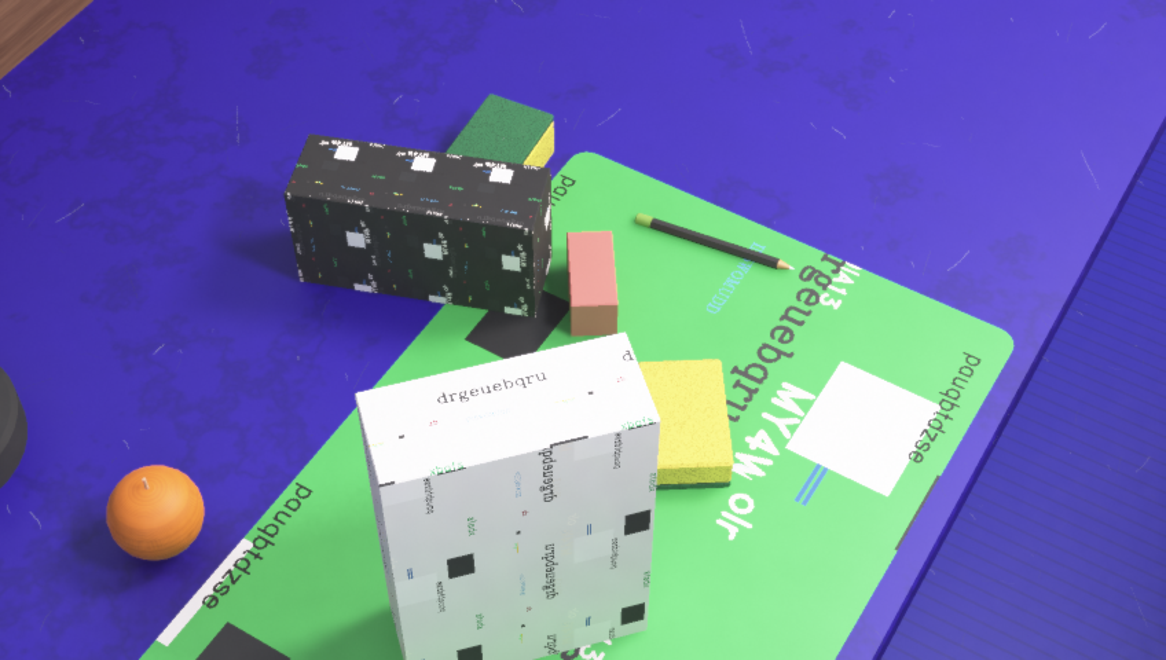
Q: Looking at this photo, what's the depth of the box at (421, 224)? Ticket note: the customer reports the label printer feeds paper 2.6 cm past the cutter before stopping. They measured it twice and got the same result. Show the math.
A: Real size ≈ 19.1 cm
Endpoints: (286, 206), (551, 244)
Size in the image = √((551 - 286)² + (244 - 206)²) = 268 px
Focal length ≈ 1720 px
Depth = focal length · real size / size in the image = 1720 · 19.1 / 268 = 122.6 cm
